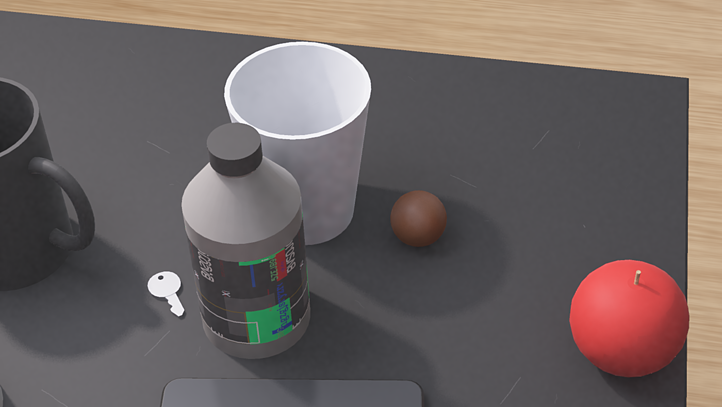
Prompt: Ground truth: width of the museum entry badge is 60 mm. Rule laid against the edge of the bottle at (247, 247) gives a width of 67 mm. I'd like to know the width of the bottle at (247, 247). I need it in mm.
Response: 67

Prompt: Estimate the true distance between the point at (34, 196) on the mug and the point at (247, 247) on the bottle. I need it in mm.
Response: 162

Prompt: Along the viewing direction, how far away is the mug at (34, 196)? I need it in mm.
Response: 797

